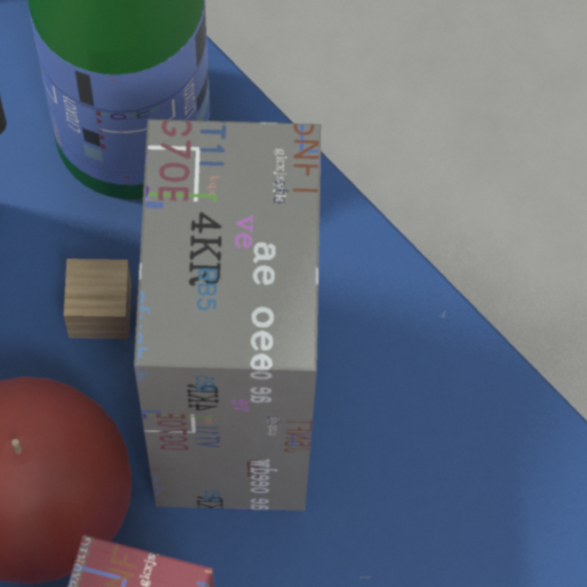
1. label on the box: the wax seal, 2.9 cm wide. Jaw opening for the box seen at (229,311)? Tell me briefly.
6 cm
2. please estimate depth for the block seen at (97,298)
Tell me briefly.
83.9 cm or so.
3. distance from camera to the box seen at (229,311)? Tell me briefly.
I'd say 68.6 cm.
